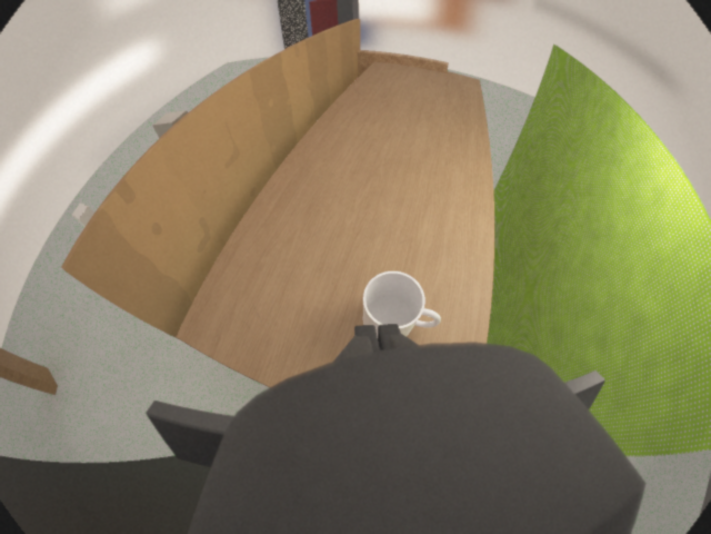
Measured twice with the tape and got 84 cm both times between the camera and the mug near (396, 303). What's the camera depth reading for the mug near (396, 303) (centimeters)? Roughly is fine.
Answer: It's 84 cm.
